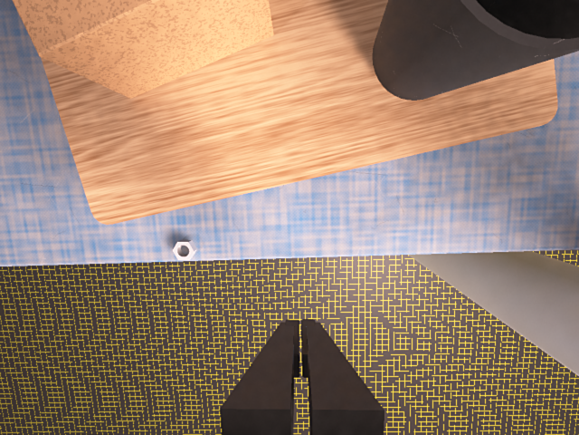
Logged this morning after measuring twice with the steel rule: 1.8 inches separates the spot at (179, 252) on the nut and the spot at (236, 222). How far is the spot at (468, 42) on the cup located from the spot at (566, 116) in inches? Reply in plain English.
It comes to 6.1 inches.
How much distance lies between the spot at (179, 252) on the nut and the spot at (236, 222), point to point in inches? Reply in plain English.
I get 1.8 inches.
